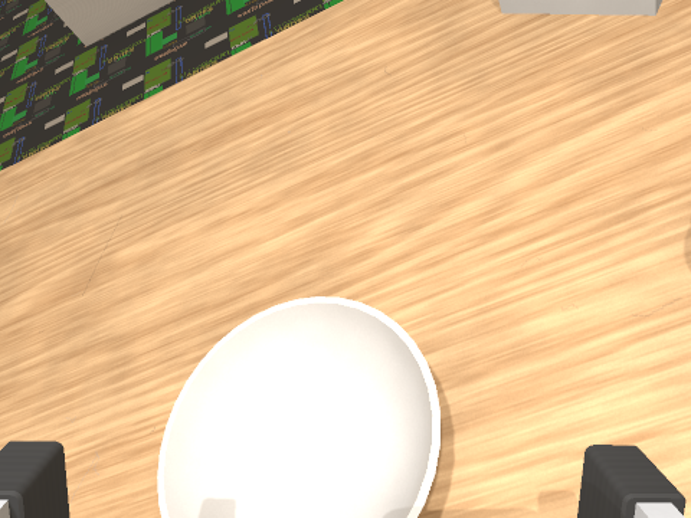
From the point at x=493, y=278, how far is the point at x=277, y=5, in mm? Around 1576 mm, point to point.
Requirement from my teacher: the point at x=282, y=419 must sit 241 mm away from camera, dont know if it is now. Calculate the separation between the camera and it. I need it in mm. Roughly 261 mm.
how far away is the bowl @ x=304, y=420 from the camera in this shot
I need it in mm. It's about 257 mm away.
